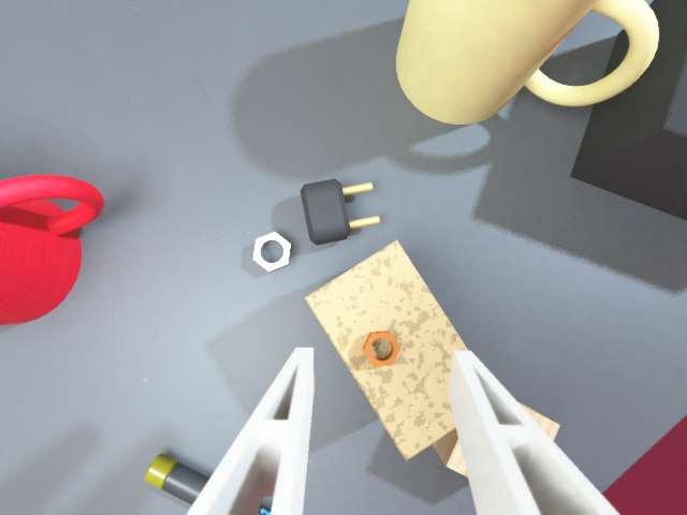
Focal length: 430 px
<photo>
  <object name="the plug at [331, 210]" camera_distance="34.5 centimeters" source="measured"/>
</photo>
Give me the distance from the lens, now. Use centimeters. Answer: 34.5
